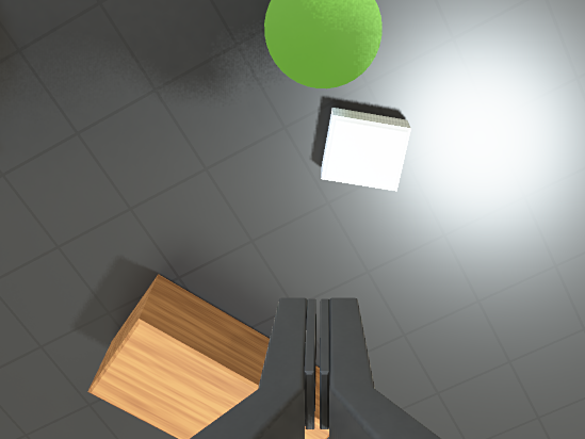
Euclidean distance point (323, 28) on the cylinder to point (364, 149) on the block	2.1 in.
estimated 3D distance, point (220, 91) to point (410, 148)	2.7 in.
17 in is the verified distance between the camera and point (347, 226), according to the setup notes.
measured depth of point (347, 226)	17 in.
